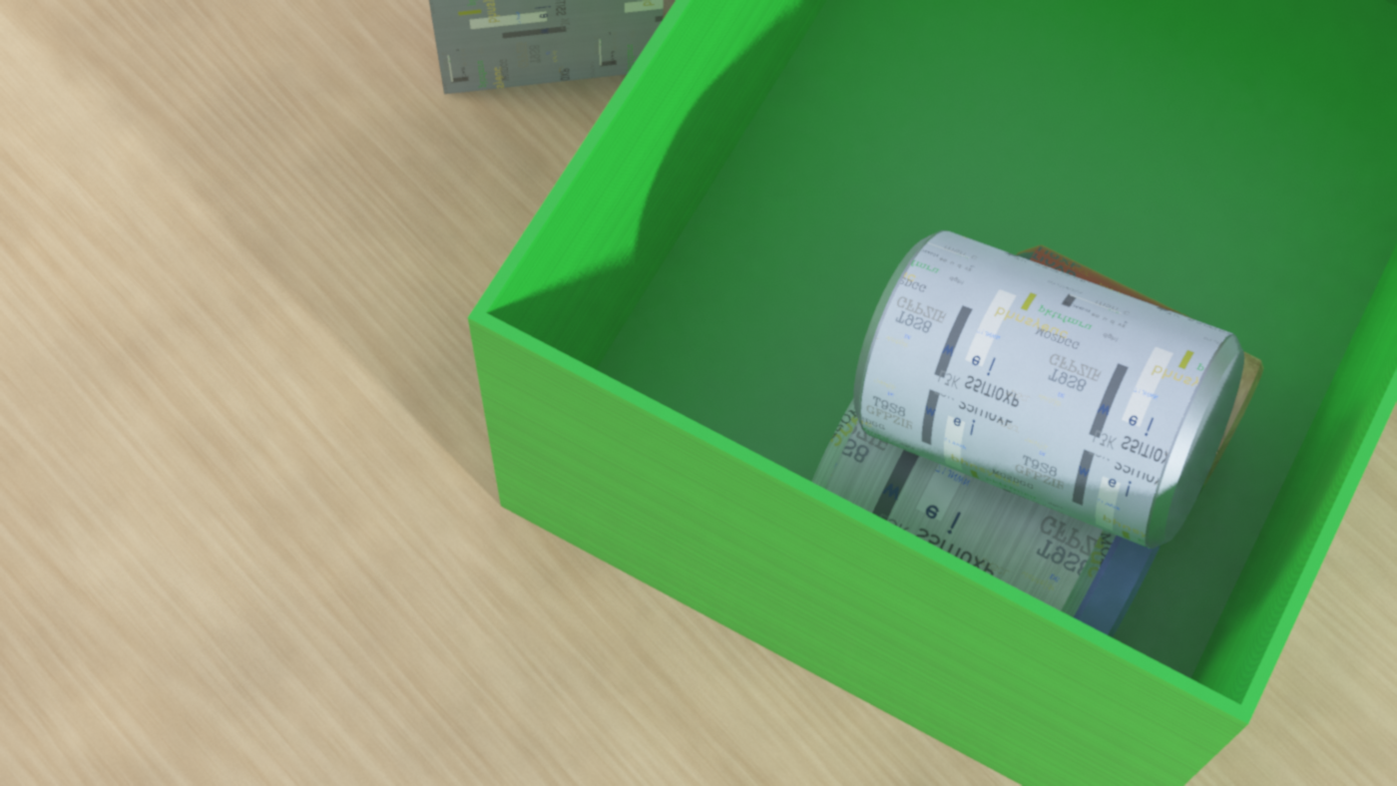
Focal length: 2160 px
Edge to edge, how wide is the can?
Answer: Roughly 72 millimetres.
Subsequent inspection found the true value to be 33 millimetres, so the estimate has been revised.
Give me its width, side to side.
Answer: 33 millimetres
